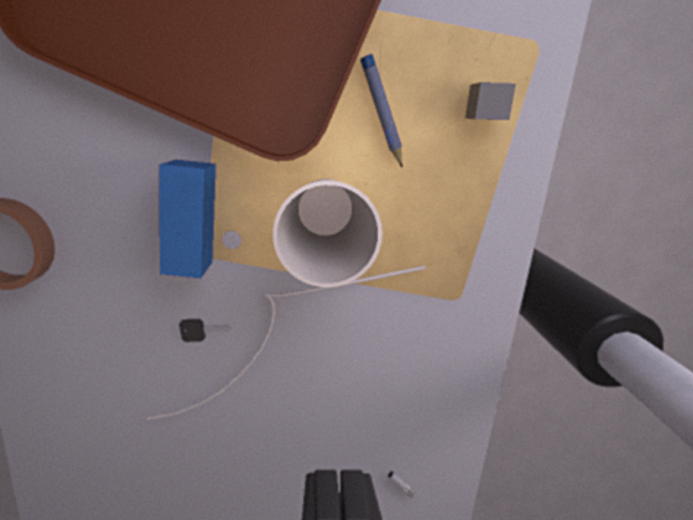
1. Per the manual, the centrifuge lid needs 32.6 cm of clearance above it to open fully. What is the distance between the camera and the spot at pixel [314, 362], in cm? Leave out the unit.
52.1
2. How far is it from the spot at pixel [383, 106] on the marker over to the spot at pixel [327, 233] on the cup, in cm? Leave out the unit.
13.1
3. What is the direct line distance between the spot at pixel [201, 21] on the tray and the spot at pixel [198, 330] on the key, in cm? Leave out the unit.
30.7
